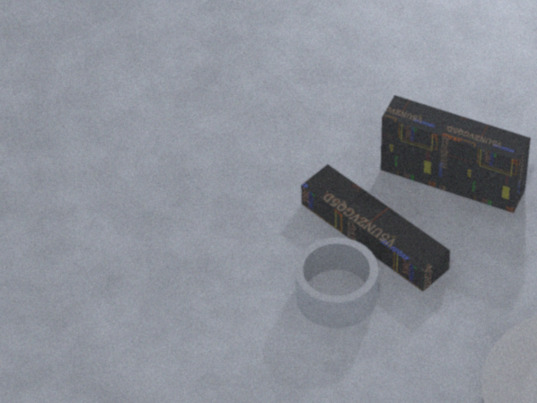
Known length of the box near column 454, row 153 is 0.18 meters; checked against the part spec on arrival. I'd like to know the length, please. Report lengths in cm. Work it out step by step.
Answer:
Actual span = 18.0 cm, as given
No estimate is needed, so the answer is 18.0 cm.
